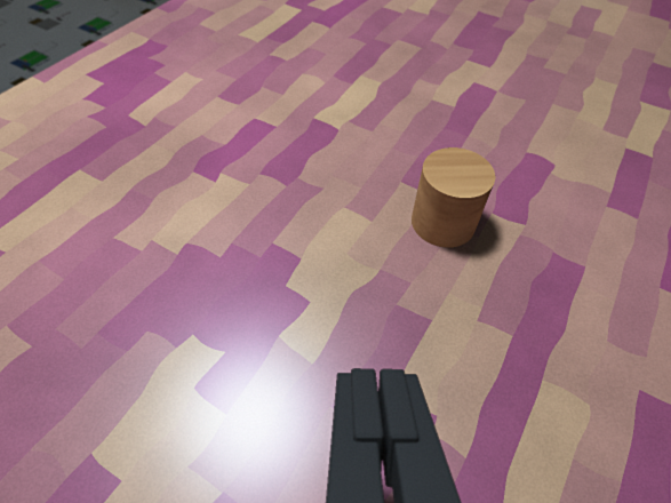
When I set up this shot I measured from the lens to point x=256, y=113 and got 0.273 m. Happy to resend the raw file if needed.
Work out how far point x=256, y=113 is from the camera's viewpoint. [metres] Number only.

0.273

